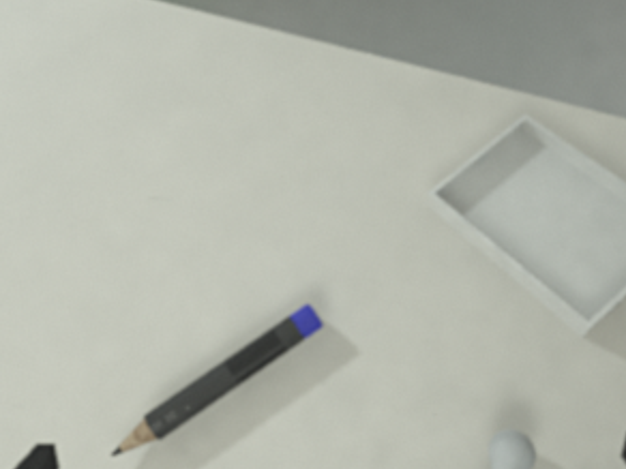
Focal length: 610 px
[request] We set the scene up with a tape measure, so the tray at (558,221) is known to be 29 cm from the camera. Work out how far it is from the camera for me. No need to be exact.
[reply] 29 cm
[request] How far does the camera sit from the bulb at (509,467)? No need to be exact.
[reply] 23 cm
